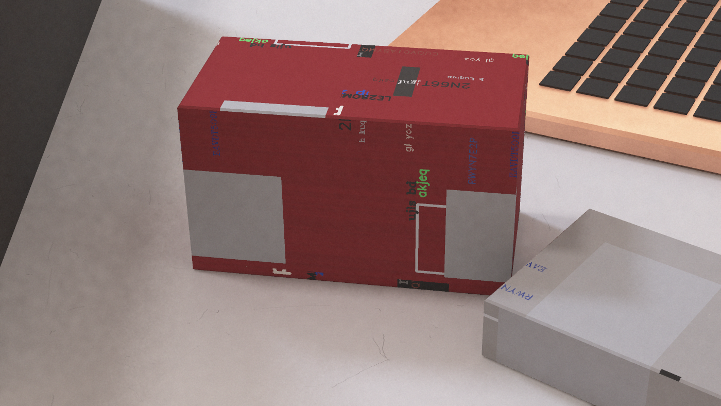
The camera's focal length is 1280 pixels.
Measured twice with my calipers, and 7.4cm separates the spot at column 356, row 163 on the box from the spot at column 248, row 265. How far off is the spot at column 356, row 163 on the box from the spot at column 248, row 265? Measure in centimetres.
7.4cm

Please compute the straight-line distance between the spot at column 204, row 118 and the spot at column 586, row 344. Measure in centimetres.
17.9cm

